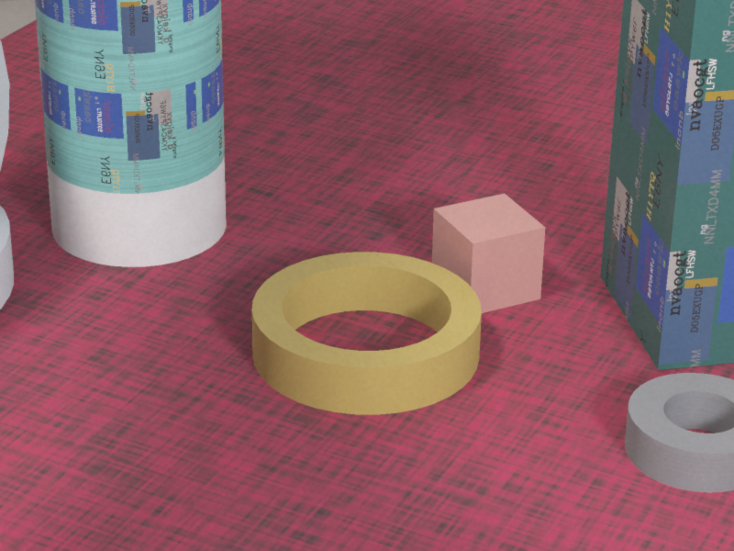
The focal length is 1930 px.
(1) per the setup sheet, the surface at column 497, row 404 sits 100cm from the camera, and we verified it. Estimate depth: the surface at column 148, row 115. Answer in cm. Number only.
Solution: 107.7
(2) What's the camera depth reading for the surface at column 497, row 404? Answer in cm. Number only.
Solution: 100
